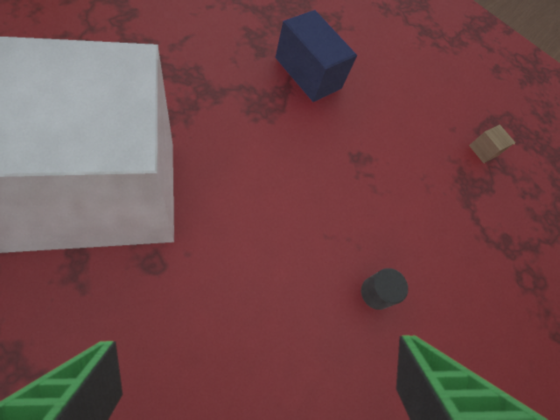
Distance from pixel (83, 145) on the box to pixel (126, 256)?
8.9 centimetres
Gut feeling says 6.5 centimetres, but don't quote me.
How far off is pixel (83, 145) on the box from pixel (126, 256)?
8.9 centimetres
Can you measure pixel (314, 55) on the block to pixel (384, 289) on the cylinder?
17.1 centimetres
